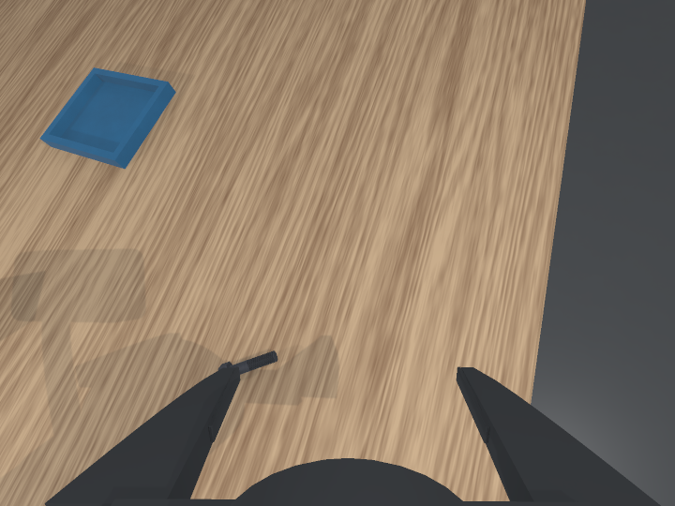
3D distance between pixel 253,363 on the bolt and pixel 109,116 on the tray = 30.9 centimetres
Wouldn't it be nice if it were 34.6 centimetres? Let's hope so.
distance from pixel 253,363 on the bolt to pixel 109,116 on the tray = 30.9 centimetres
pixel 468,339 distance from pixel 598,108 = 118.4 centimetres
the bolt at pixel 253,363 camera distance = 25.5 centimetres
